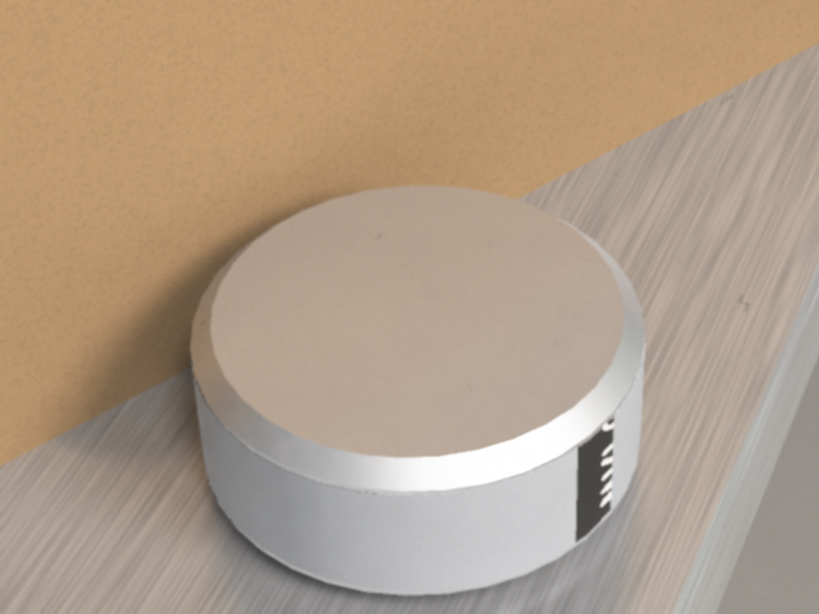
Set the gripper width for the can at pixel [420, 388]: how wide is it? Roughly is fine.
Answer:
In reality, the can at pixel [420, 388] is 8 centimeters wide.
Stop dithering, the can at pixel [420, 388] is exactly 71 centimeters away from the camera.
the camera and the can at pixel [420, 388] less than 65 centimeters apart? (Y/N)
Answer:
N
